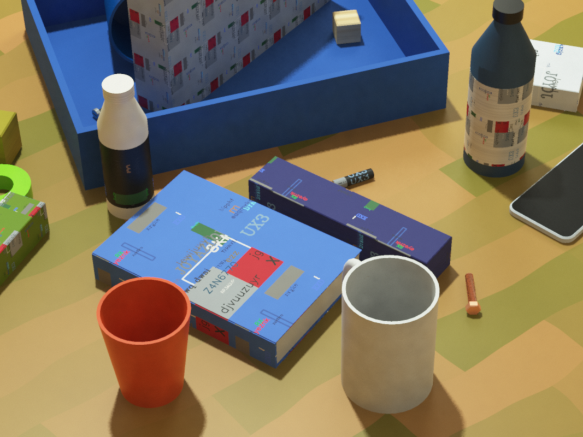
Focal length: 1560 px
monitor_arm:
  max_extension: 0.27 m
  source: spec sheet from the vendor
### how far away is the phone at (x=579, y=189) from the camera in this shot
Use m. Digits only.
1.57

